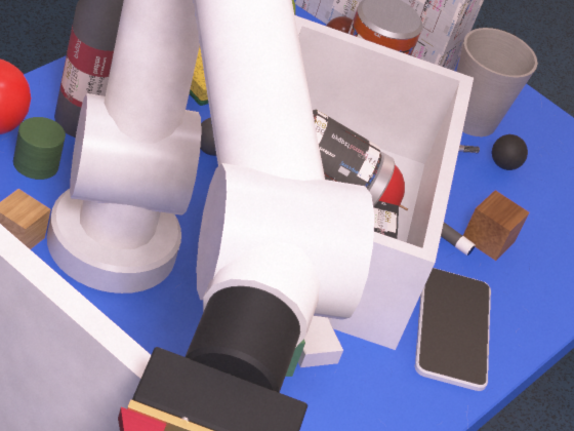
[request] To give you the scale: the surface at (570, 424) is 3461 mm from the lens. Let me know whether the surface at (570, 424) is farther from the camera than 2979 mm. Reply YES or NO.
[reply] YES
